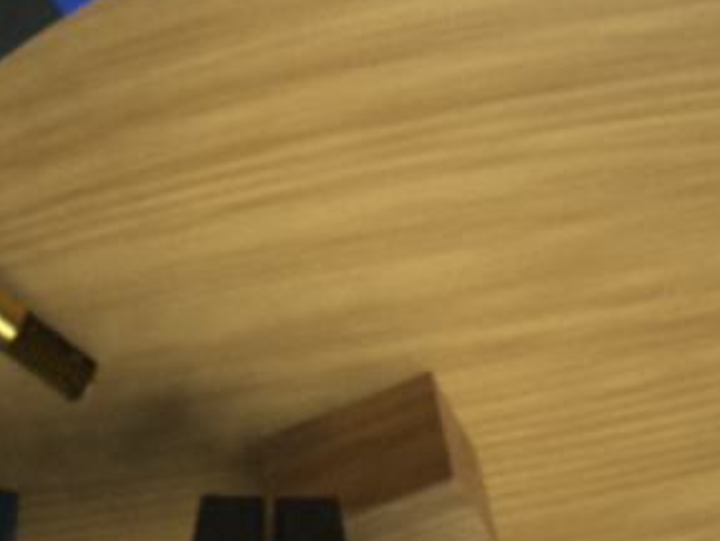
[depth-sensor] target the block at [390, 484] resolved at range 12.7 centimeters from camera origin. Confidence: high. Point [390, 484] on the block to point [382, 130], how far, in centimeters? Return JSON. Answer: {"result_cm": 6.3}
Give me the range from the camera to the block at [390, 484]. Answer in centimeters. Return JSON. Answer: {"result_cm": 12.7}
